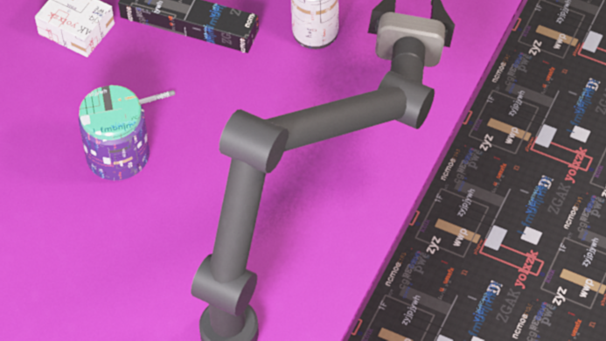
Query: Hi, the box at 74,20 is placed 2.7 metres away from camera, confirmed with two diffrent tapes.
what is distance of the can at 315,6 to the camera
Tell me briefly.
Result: The camera is separated from the can at 315,6 by 2.65 metres.
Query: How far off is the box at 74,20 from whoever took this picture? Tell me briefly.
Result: Seen from the camera, the box at 74,20 lies at a depth of 2.7 metres.
